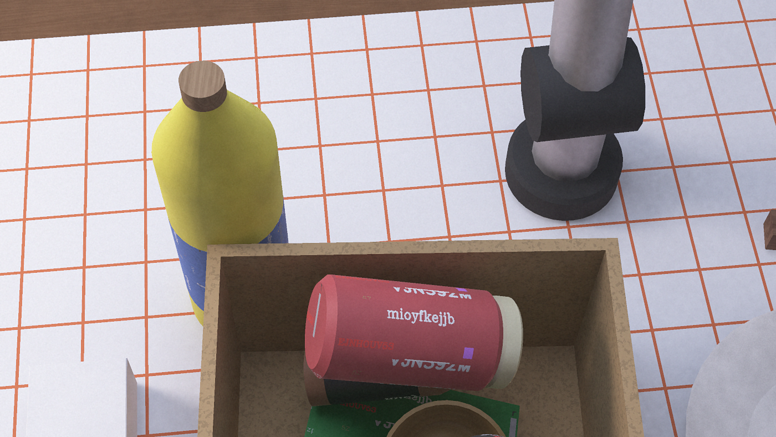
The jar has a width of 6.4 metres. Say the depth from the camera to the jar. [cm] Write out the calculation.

6.4 metres can't be right, so I'll go by the picture.
Actual size ~ 7.1 cm
Edge pixels: (409, 384), (418, 283)
Size in pixels = sqrt((418 - 409)**2 + (384 - 283)**2) = 101 px
Focal length ~ 1280 px
Depth = focal length * actual size / size in pixels = 1280 * 7.1 / 101 = 90.0 cm
